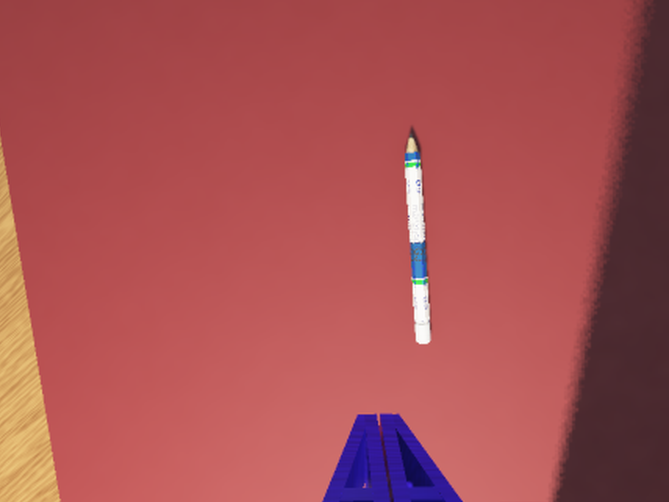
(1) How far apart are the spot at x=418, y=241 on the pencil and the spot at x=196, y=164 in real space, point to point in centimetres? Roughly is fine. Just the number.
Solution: 16
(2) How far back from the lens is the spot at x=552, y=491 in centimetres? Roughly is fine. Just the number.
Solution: 29
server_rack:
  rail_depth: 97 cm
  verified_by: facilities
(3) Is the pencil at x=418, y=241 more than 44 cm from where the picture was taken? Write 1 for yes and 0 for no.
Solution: 0
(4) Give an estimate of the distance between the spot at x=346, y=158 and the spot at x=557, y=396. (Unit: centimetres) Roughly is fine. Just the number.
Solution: 20
